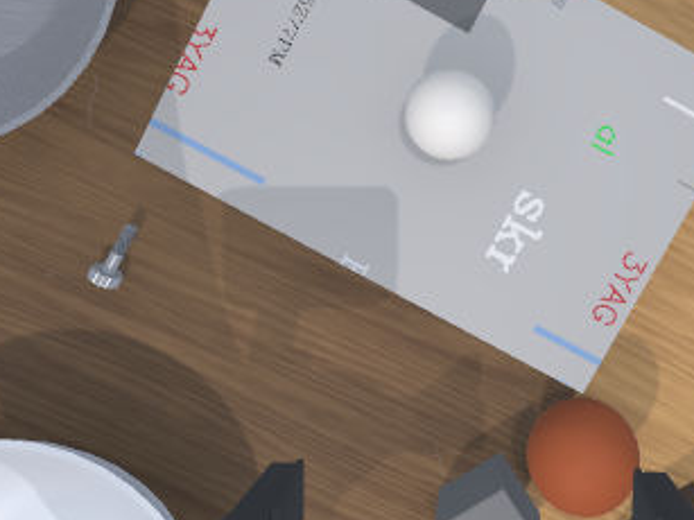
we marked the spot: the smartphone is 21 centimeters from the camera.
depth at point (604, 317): 23 centimeters
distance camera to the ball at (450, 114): 20 centimeters
